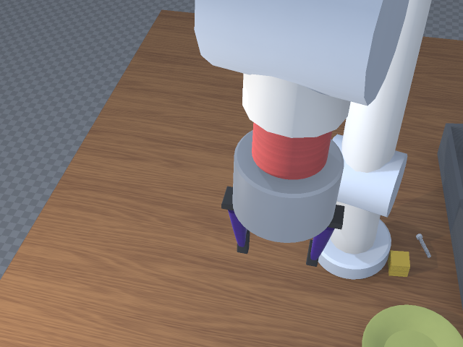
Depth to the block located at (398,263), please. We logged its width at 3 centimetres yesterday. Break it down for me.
Real span = 3.0 cm (as stated)
Endpoints: (388, 263), (409, 263)
Apparent span = 409 - 388 = 21 px
Focal length ~ 610 px
Depth = focal length * real span / apparent span = 610 * 3.0 / 21 = 87.1 cm
